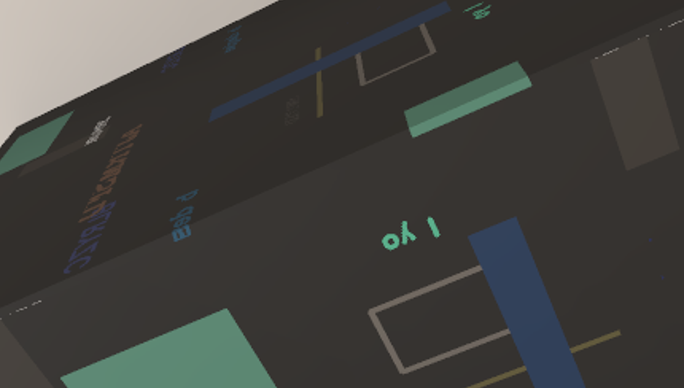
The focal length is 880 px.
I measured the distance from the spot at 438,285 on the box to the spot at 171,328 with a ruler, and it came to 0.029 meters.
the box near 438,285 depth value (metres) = 0.093
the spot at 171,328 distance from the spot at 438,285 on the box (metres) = 0.029
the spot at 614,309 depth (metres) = 0.095
